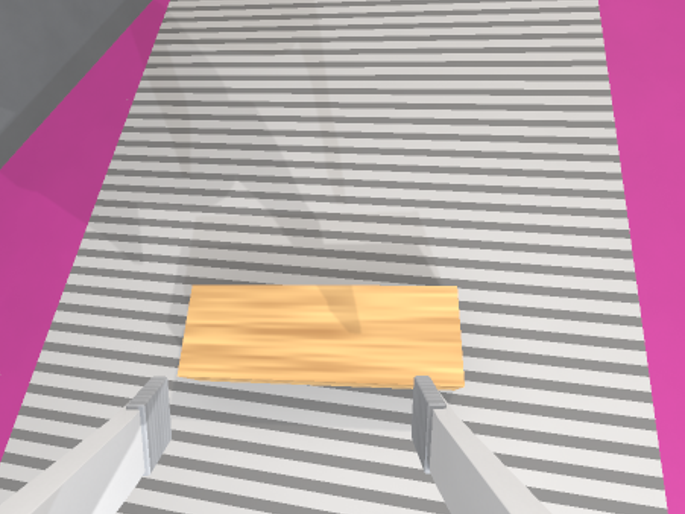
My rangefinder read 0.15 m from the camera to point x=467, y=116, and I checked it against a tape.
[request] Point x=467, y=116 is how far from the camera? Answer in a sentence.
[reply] The camera is 0.15 m from point x=467, y=116.
